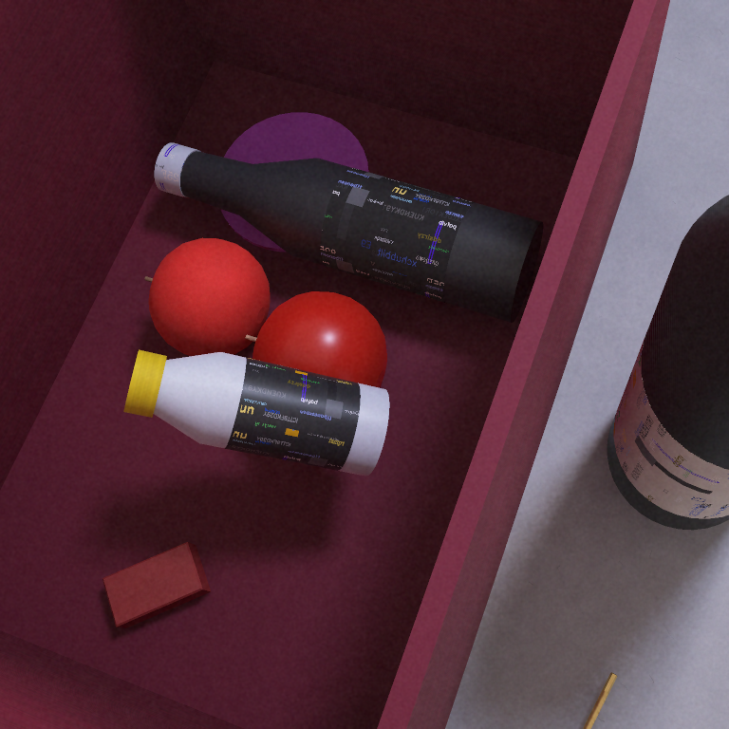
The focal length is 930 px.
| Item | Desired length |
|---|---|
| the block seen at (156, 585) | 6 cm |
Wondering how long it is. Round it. around 5 cm
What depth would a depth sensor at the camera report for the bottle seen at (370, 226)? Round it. around 51 cm
